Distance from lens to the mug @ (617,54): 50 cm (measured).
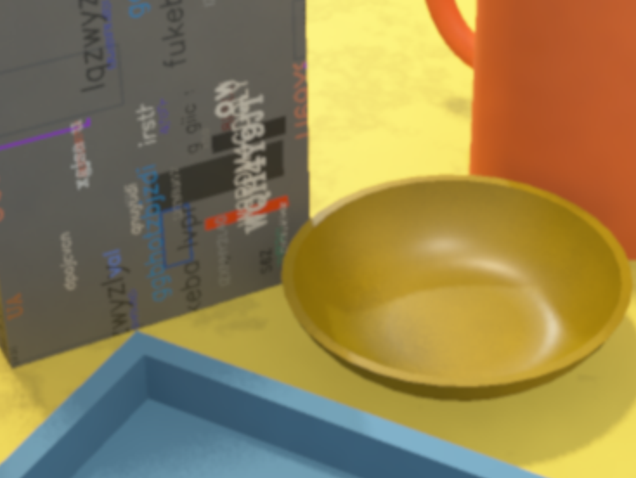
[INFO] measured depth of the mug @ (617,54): 50 cm
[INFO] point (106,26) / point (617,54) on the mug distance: 14 cm
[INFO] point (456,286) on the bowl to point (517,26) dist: 8 cm
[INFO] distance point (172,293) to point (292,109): 6 cm
